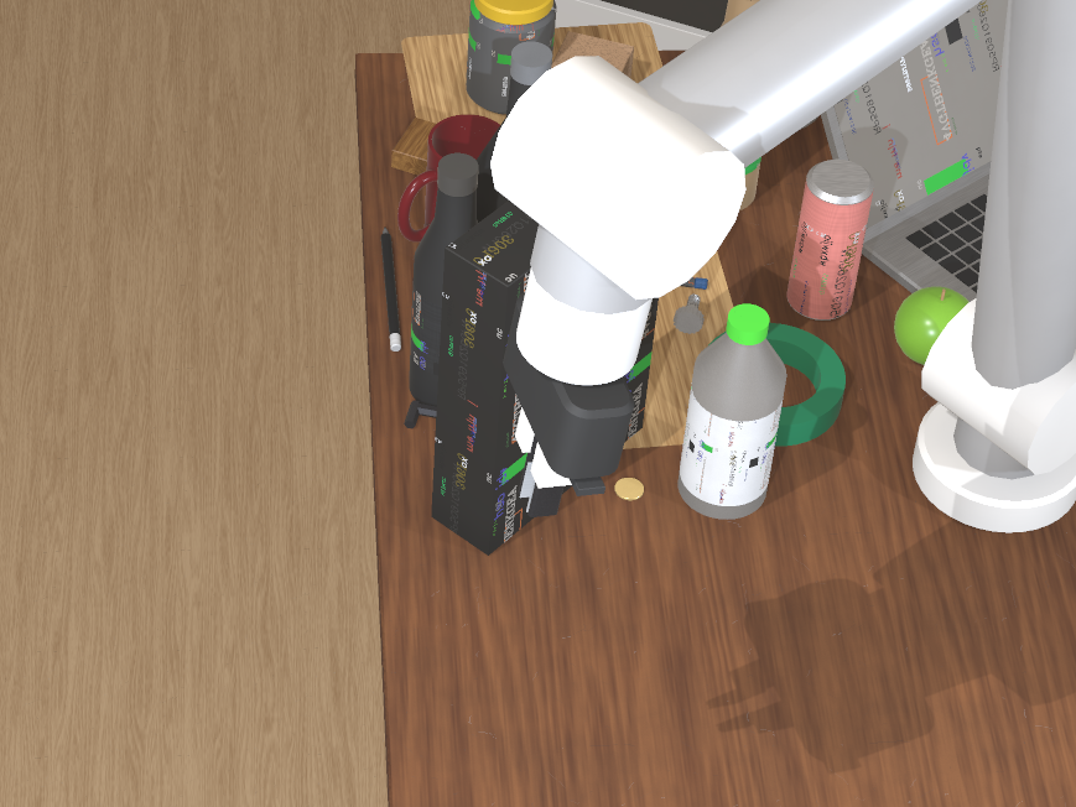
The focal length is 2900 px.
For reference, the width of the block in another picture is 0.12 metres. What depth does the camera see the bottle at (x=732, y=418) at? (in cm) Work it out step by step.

Physical size ≈ 6.7 cm
Edges: (689, 404), (779, 419)
Apparent size = √((779 - 689)² + (419 - 404)²) = 91 px
Distance from the camera = focal length × physical size / apparent size = 2900 × 6.7 / 91 = 213.5 cm
